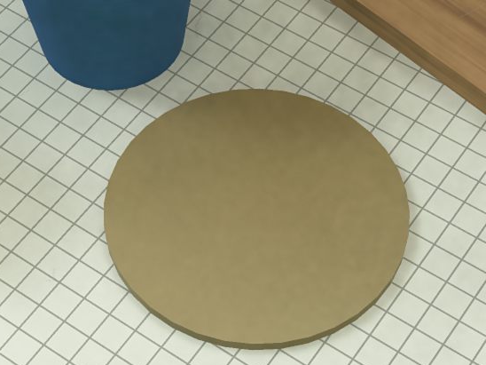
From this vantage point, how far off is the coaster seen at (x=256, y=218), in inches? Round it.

~15 inches.

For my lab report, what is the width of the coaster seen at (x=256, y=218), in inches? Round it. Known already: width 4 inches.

4 inches.

